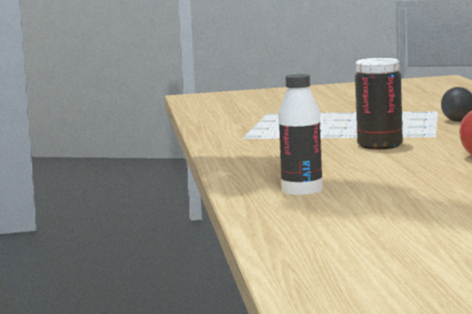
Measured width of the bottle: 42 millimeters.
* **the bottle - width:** 42 millimeters
